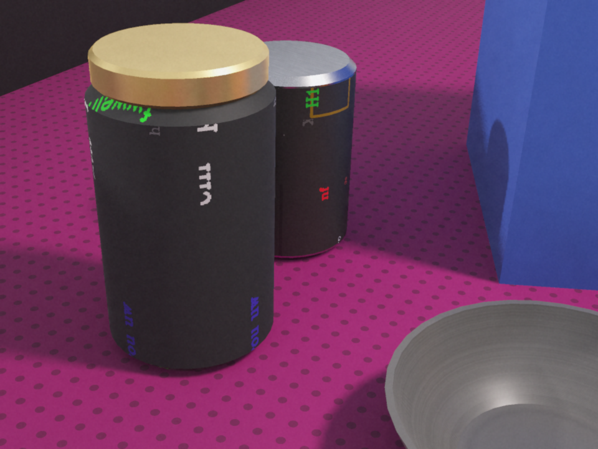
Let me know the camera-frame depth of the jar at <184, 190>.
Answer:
32.2 centimetres
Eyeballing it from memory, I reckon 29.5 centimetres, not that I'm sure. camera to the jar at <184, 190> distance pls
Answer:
32.2 centimetres
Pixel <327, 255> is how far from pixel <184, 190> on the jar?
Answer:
16.3 centimetres
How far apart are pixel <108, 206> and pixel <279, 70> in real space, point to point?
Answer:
12.8 centimetres
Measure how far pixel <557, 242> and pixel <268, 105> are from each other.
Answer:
19.1 centimetres
